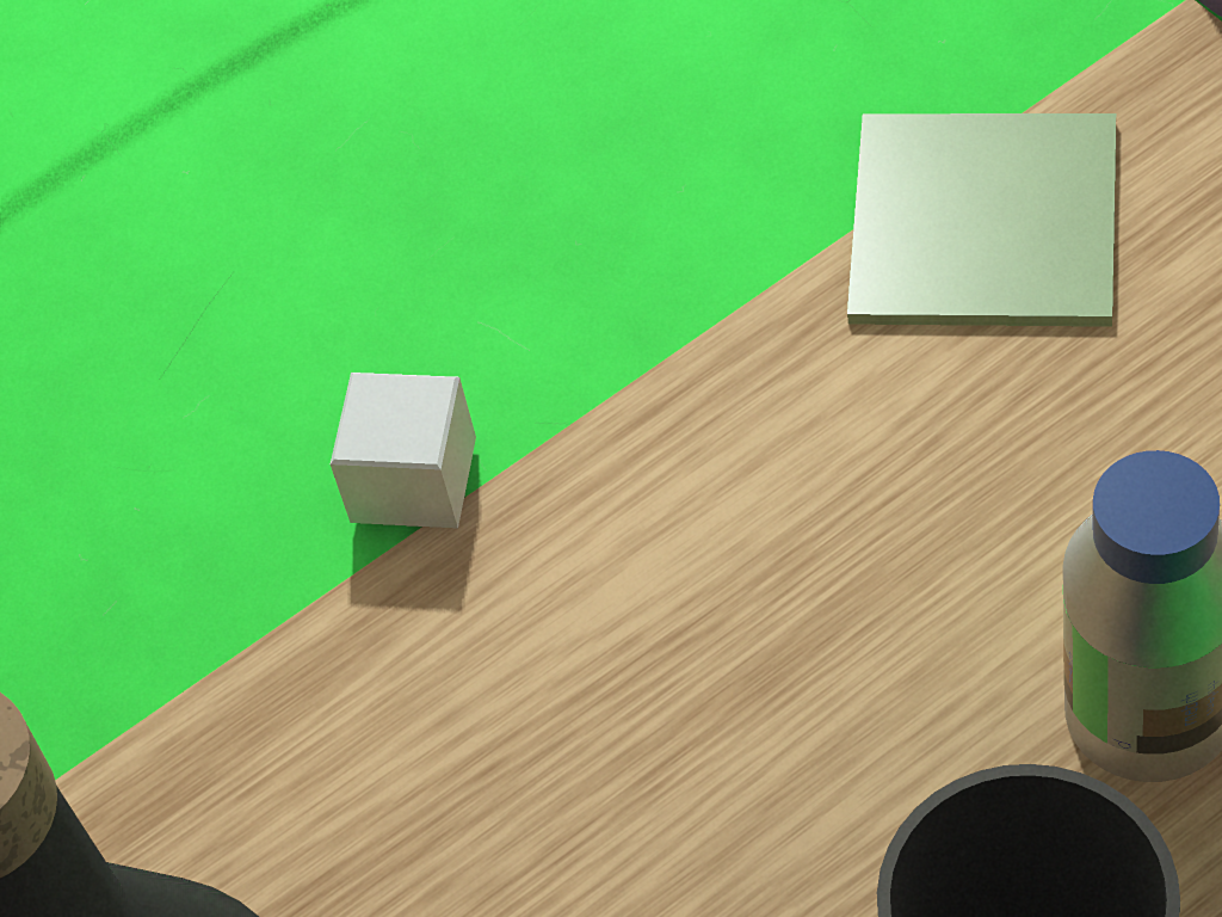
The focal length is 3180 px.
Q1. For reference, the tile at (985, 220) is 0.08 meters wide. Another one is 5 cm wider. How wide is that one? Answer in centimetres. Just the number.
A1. 13

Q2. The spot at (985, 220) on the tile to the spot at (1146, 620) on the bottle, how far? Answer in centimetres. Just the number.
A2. 21

